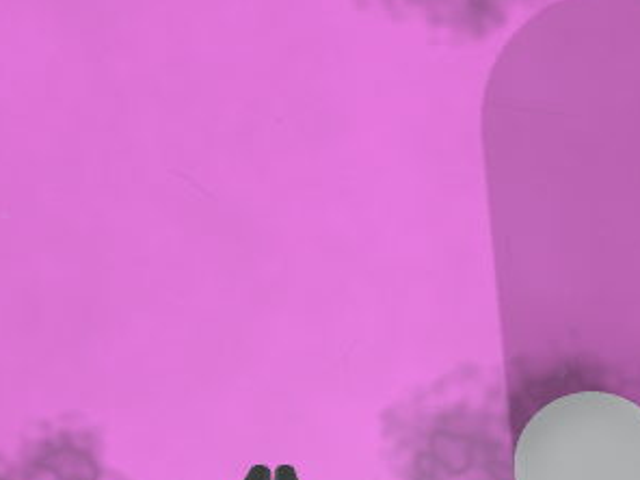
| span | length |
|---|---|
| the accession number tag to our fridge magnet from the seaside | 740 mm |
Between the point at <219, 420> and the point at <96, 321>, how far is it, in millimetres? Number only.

53

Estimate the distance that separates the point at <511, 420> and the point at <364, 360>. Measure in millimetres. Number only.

52

